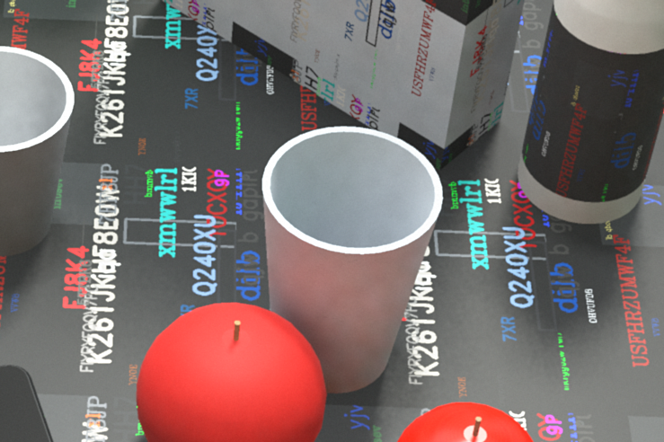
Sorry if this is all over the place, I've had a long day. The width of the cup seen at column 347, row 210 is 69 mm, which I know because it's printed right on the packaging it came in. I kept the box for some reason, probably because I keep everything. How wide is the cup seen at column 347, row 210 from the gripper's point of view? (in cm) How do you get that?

Physical span = 6.9 cm (as stated)
So the width is 6.9 cm.
